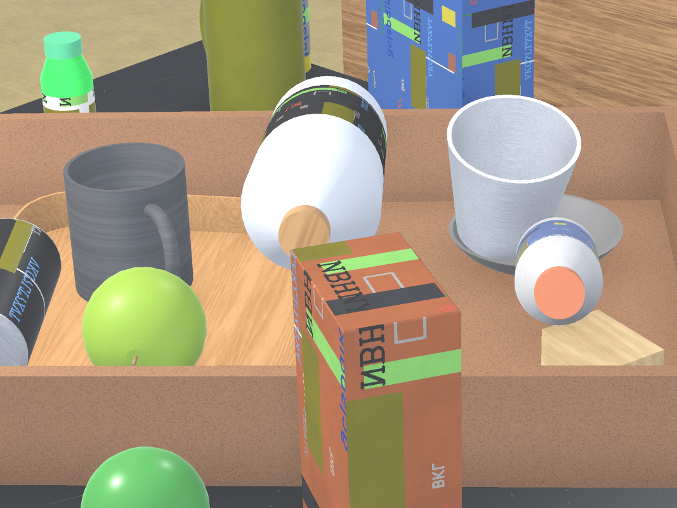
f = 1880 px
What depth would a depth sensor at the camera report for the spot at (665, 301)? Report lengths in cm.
roughly 128.9 centimeters
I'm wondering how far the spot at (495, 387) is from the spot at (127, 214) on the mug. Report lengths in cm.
roughly 32.2 centimeters
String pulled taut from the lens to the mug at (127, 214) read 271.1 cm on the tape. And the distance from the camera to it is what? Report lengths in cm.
271.1 centimeters
